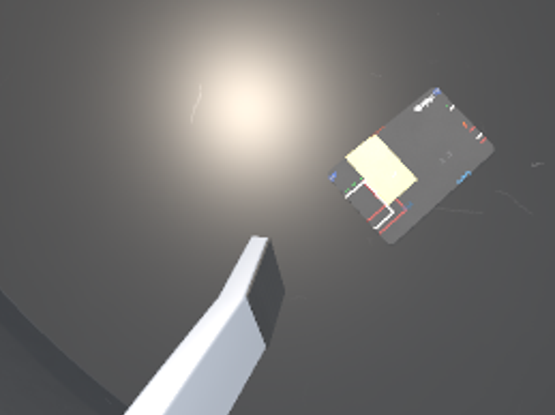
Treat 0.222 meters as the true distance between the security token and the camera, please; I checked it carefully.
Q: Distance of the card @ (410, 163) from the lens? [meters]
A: About 0.261 meters.
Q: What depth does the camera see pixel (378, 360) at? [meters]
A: About 0.244 meters.
